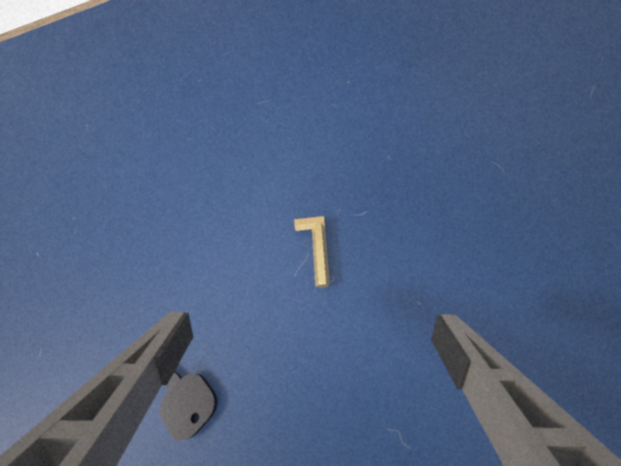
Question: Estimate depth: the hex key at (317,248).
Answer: Approximately 0.144 m.

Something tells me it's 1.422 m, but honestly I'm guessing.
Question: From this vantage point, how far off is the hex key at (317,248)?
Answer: Approximately 0.144 m.

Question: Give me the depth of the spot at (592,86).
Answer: Approximately 0.183 m.

